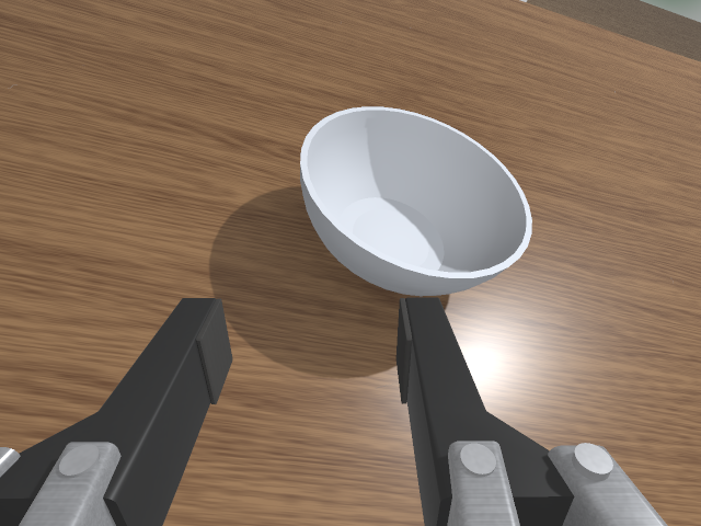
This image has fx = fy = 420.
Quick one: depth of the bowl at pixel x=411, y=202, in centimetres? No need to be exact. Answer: 25 cm
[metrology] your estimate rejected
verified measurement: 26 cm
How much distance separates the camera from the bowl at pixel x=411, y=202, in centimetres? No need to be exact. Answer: 26 cm
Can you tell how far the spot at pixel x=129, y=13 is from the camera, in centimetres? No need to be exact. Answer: 32 cm
